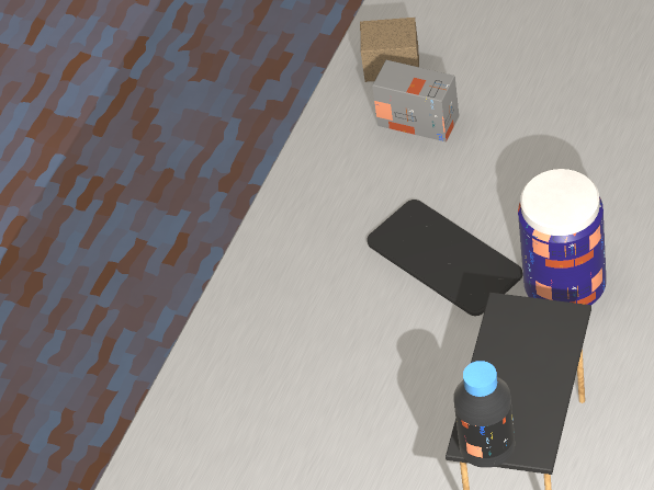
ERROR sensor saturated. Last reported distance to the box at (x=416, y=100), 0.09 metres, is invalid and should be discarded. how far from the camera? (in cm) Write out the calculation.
Real size ≈ 9.3 cm
Edge pixels: (373, 91), (458, 110)
Size in the image = √((458 - 373)² + (110 - 91)²) = 87 px
Focal length ≈ 2710 px
Distance from the camera = focal length · real size / size in the image = 2710 · 9.3 / 87 = 289.7 cm
